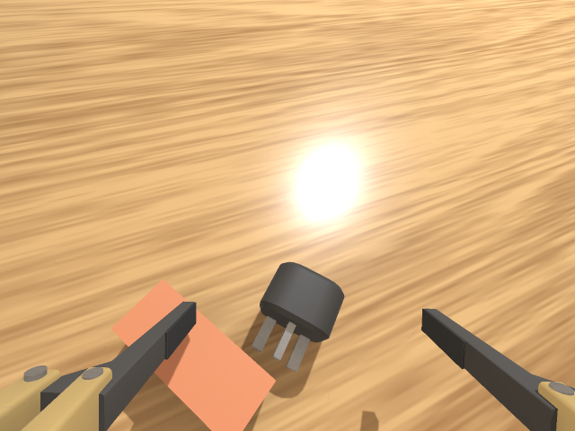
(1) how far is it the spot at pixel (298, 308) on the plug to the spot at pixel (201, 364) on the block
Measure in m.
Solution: around 0.053 m
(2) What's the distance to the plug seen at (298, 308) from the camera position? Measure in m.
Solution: around 0.138 m
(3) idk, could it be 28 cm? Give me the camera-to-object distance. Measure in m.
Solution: around 0.138 m
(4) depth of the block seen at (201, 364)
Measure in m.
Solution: around 0.13 m
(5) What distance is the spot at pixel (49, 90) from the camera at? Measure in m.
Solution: around 0.24 m
